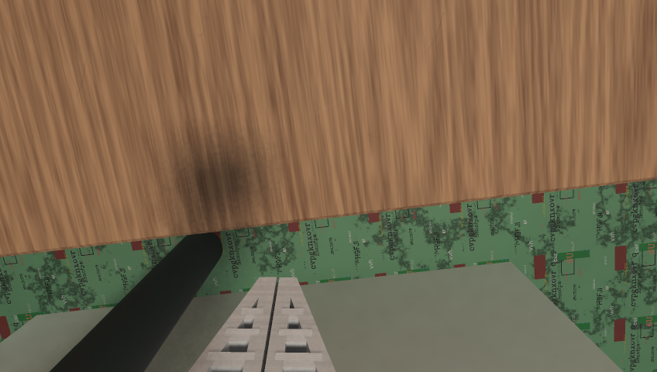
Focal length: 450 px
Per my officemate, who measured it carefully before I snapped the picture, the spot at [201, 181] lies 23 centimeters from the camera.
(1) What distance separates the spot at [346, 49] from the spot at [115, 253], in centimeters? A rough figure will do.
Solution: about 93 centimeters
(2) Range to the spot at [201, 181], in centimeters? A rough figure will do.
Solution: 23 centimeters
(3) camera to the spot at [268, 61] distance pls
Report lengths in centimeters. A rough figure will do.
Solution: about 22 centimeters
